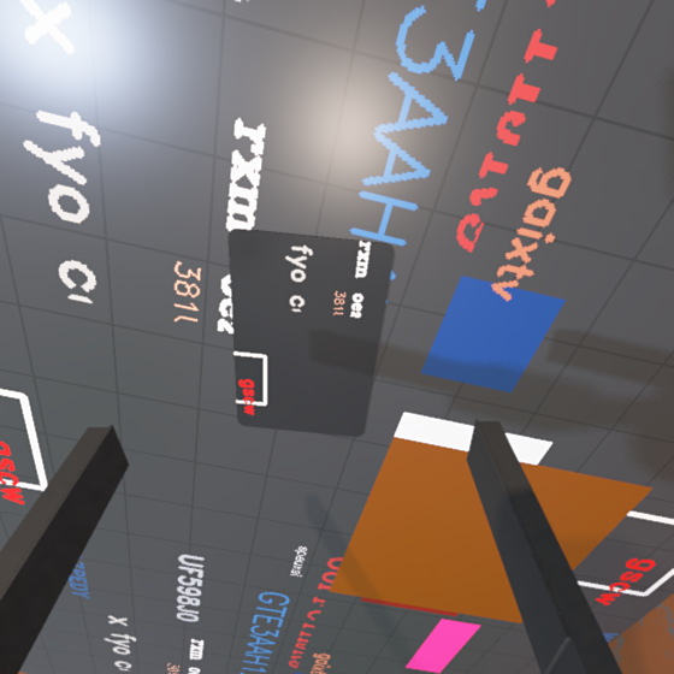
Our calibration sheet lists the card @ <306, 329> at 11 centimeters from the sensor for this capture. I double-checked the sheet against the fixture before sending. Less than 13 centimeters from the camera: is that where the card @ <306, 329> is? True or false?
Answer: True.
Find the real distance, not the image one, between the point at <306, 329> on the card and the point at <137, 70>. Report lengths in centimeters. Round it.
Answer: 7
